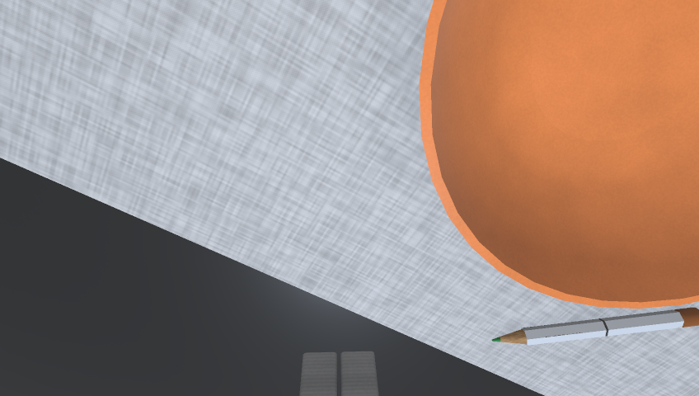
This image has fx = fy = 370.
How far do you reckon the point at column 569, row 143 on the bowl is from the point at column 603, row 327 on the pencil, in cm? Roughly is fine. 11 centimeters
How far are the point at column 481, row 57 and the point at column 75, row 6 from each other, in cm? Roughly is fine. 14 centimeters
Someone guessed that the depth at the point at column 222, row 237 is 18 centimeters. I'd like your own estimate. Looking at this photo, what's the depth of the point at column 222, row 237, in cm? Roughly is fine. 17 centimeters
